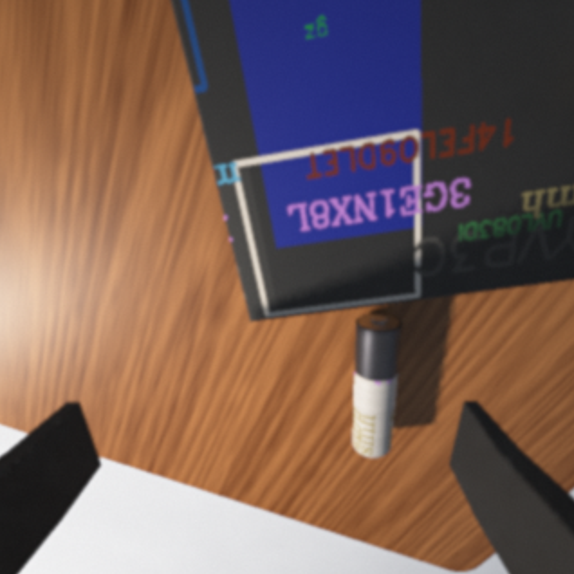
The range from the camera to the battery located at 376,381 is 13.3 centimeters.
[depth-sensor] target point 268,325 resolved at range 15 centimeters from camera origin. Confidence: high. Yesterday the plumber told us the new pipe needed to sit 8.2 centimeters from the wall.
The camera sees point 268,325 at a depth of 15 centimeters.
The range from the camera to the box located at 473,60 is 9 centimeters.
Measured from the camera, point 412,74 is 9.2 centimeters away.
